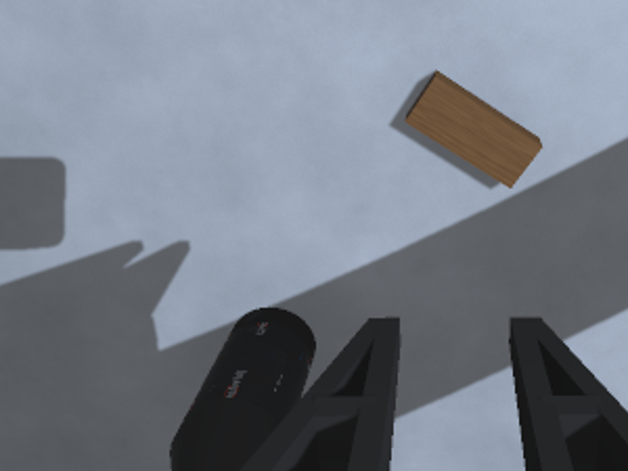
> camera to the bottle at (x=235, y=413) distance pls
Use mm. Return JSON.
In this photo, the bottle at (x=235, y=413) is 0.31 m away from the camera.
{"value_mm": 310}
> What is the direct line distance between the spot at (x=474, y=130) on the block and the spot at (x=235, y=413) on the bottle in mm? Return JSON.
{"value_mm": 170}
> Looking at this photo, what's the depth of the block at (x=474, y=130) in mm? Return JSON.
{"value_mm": 296}
